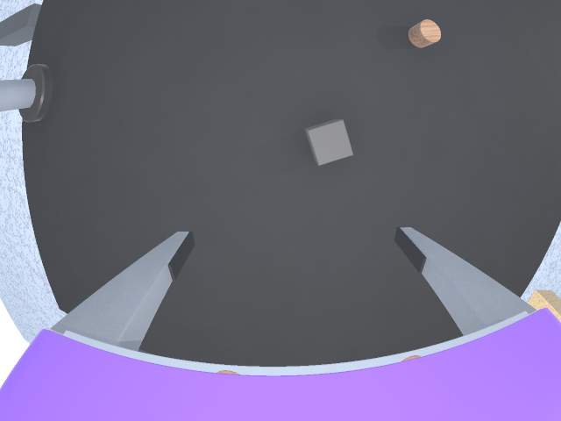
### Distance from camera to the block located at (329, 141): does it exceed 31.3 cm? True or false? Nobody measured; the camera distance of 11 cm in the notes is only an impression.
false

